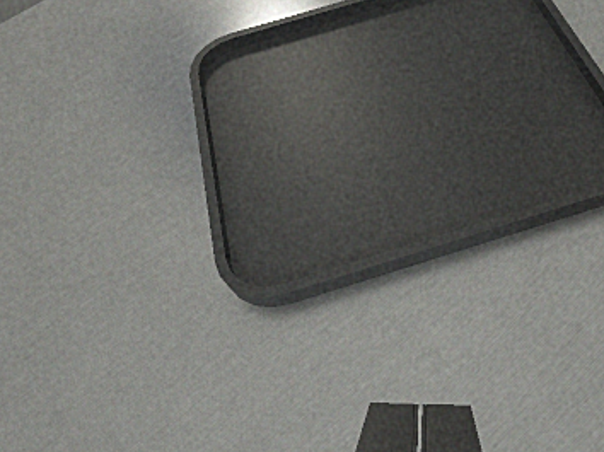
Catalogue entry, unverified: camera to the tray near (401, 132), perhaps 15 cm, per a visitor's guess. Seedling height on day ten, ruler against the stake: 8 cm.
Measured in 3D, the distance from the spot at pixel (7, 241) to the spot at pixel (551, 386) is 34 cm.
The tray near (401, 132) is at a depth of 35 cm.
